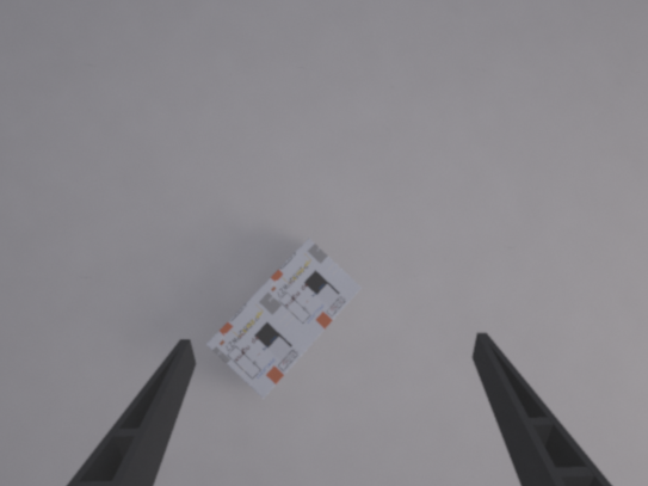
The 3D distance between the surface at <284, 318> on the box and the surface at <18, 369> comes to 0.268 m.
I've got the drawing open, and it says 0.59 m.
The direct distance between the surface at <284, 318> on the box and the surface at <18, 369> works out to 0.59 m.
